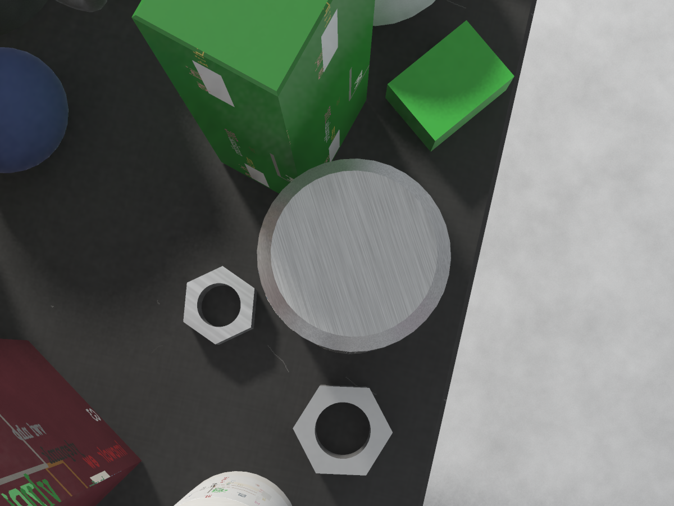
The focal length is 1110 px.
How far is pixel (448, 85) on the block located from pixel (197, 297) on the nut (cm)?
12.4
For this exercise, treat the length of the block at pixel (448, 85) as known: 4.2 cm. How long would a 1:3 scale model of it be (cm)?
1.4
